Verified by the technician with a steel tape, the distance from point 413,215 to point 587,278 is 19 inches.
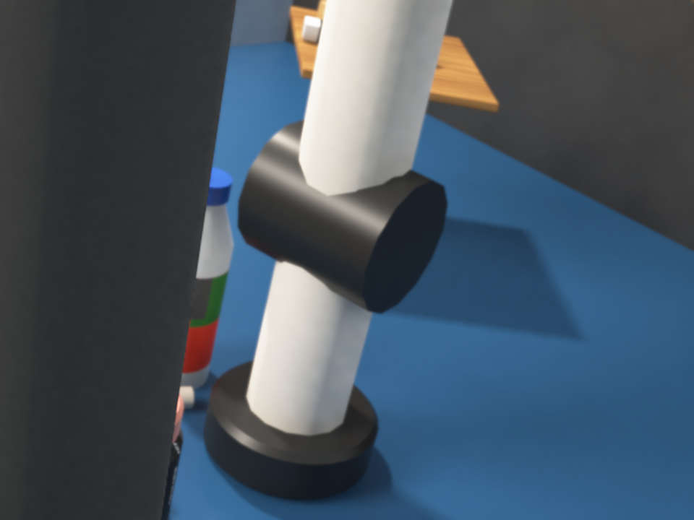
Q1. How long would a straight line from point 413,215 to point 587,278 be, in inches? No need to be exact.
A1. 19 inches.

